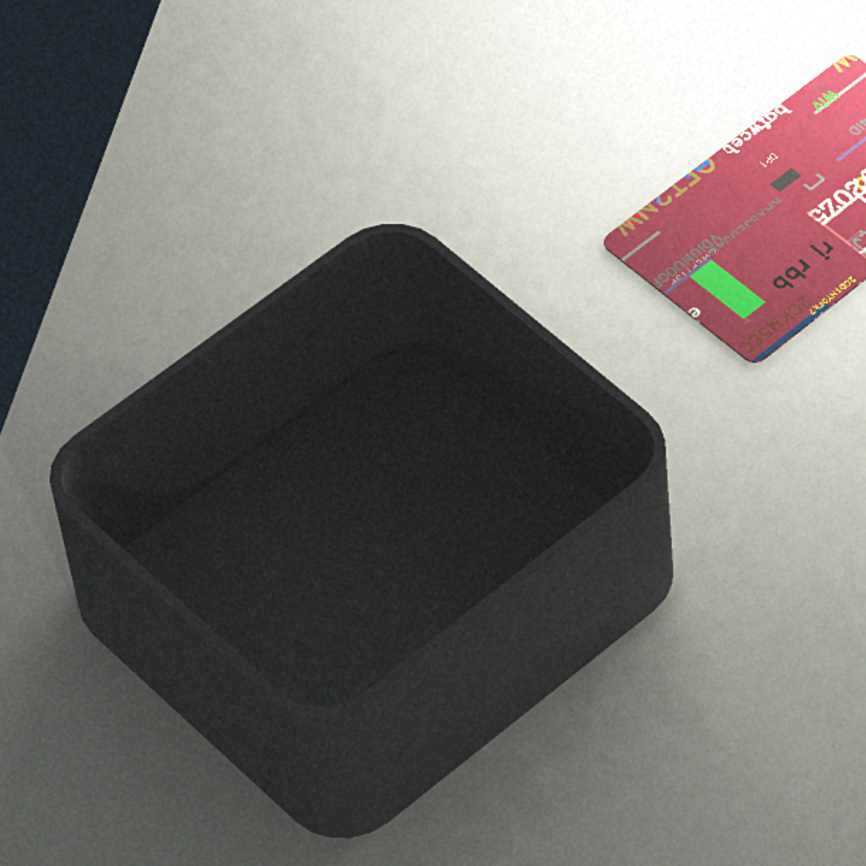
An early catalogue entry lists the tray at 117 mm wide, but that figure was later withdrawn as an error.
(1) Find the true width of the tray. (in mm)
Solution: Probably around 120 mm.
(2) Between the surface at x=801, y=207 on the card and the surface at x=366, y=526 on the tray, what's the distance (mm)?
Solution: About 139 mm apart.
